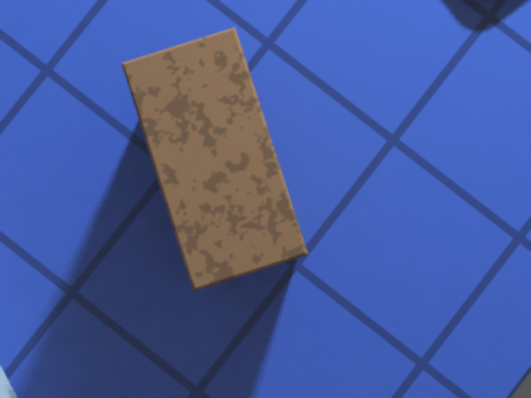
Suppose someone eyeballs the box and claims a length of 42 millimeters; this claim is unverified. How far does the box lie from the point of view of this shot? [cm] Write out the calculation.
True size ≈ 6.9 cm
Opposite edges: (177, 45), (250, 272)
Apparent size = sqrt((250 - 177)^2 + (272 - 45)^2) = 238 px
Focal length ≈ 810 px
Depth = focal length * true size / apparent size = 810 * 6.9 / 238 = 23.5 cm
